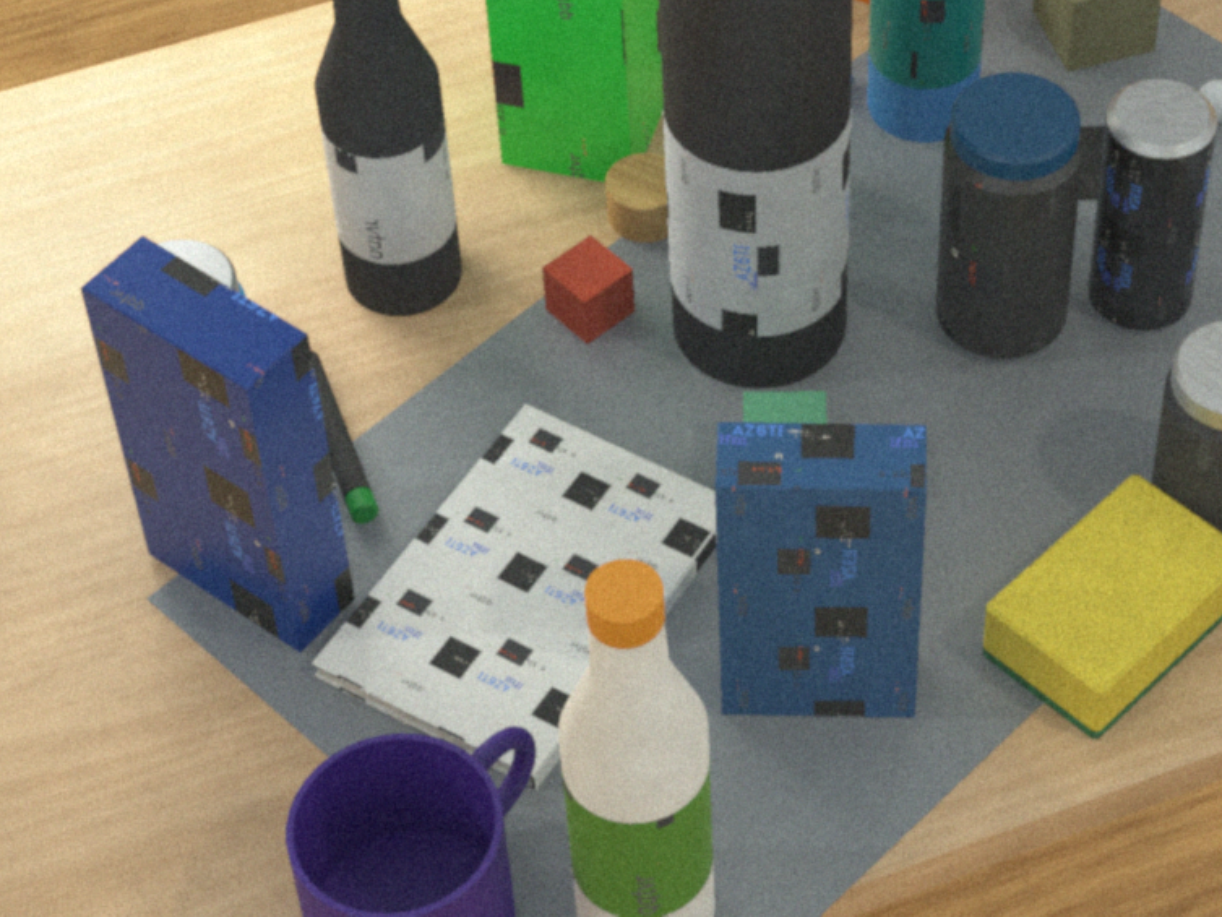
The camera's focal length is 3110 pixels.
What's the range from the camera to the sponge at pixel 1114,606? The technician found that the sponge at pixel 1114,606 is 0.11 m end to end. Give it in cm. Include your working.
True size = 11.0 cm, as given
Opposite edges: (1025, 688), (1202, 520)
Size in pixels = √((1202 - 1025)² + (688 - 520)²) = 244 px
Distance from the camera = focal length · true size / size in pixels = 3110 · 11.0 / 244 = 140.2 cm
